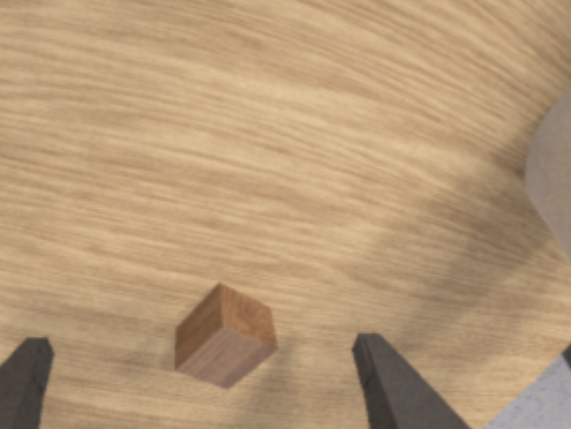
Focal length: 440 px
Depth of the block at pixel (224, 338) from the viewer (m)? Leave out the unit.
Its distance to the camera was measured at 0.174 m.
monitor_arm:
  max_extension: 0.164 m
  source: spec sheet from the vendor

0.174

